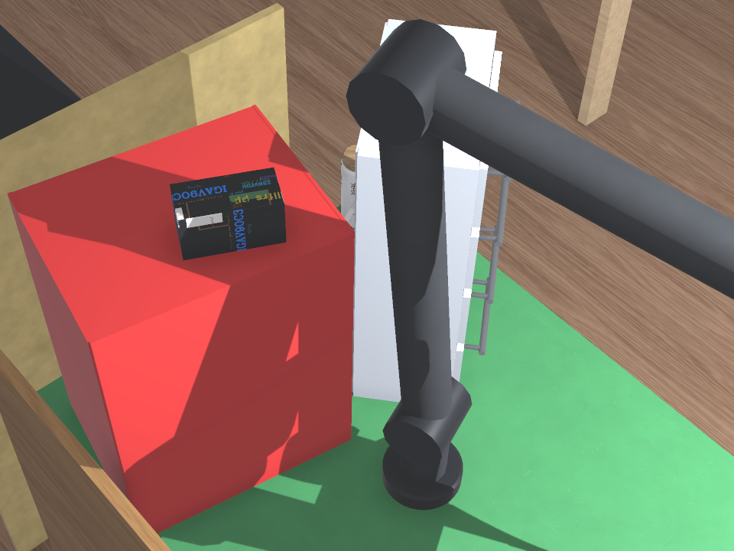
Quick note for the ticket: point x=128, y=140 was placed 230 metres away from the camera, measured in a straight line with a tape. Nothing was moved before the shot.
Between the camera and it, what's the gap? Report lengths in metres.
230 metres can't be right. It looks like about 2.17 metres.

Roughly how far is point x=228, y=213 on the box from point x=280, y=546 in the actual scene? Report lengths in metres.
0.57 metres

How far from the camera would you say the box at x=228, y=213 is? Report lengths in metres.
1.42 metres

